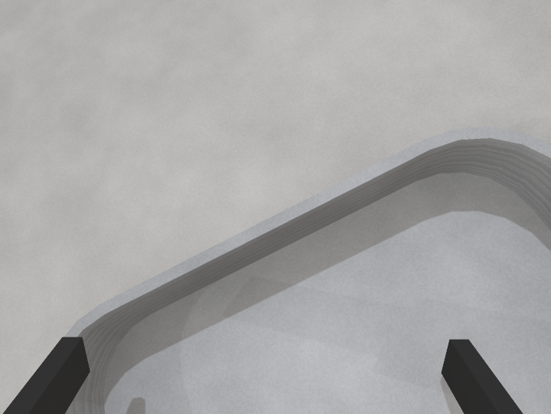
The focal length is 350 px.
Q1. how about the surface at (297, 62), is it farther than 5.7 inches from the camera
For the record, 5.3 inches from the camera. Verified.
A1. No.

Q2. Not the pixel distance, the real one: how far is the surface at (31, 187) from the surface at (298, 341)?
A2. 4.9 inches.

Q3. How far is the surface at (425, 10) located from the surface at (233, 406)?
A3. 5.9 inches.

